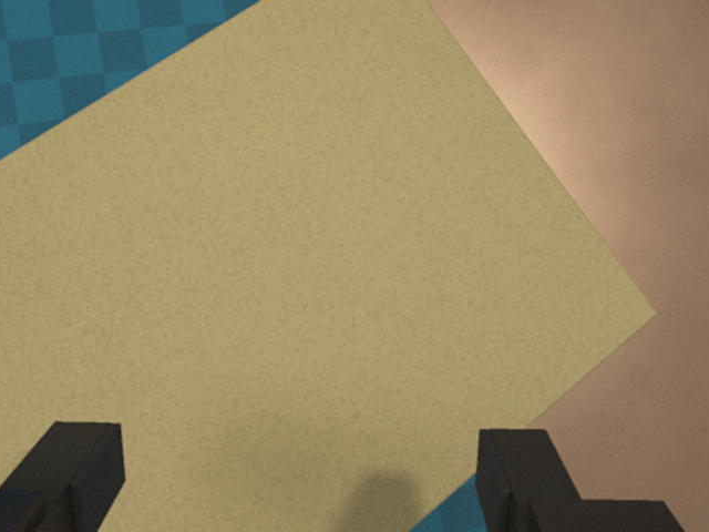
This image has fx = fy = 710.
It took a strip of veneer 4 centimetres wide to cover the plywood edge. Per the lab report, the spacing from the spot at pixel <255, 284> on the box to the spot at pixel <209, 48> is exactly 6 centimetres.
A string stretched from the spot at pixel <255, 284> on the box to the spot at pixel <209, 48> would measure 6 centimetres.
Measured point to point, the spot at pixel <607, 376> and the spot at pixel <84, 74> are 20 centimetres apart.
